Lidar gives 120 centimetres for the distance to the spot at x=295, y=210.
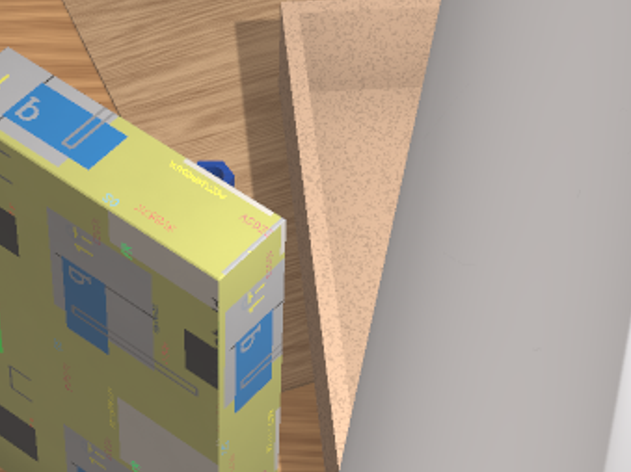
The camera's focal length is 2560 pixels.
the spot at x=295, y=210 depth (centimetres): 120
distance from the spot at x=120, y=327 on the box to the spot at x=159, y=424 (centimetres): 4.9
